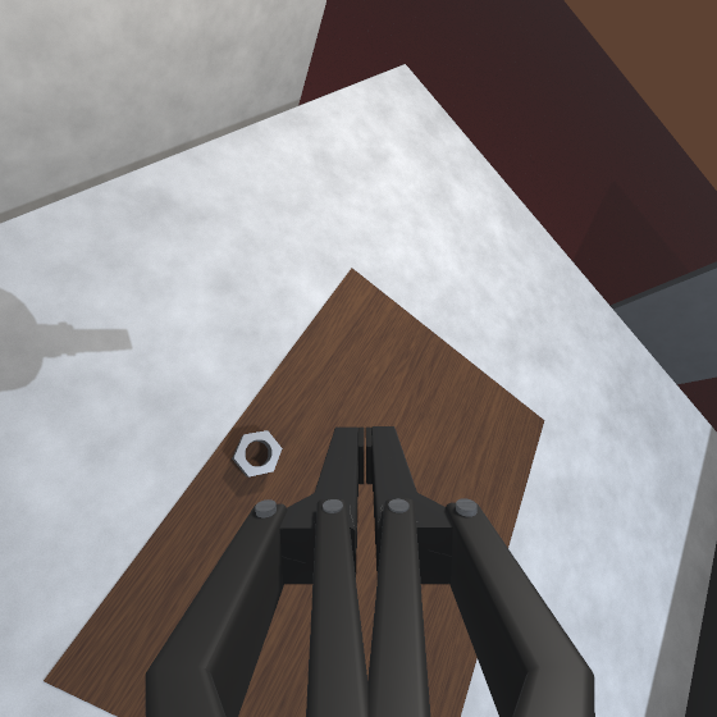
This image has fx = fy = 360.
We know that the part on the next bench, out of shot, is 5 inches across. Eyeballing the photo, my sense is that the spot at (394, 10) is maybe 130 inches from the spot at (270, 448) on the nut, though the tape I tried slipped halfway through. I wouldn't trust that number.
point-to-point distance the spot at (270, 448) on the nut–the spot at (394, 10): 108 inches
